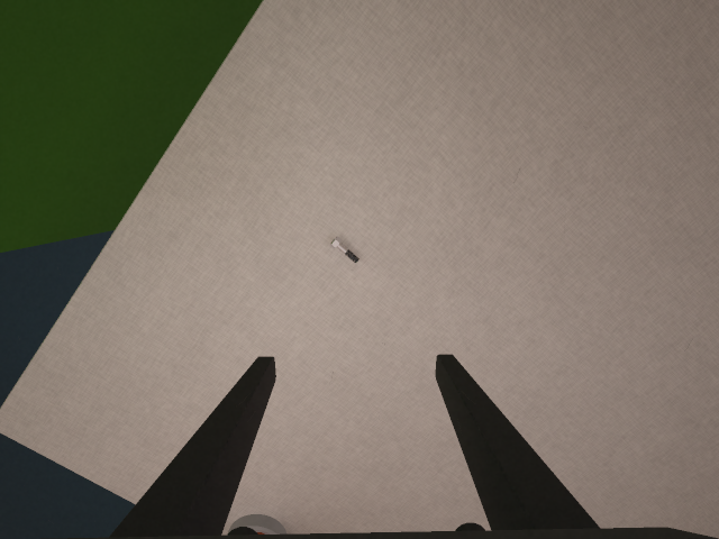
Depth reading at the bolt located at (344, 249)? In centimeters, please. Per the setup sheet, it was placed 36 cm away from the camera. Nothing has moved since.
36 cm
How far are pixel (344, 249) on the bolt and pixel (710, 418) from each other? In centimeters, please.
56.7 cm
